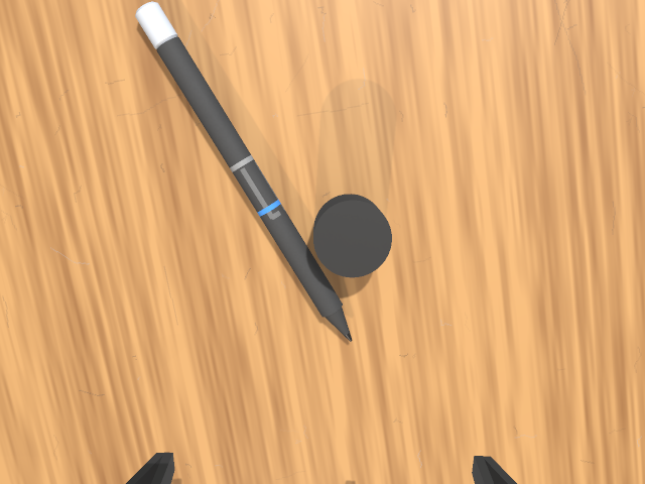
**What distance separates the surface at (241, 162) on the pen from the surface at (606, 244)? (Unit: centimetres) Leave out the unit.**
14.4

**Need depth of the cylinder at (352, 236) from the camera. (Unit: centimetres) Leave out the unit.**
21.1

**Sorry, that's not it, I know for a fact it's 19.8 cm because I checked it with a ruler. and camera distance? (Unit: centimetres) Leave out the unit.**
19.8

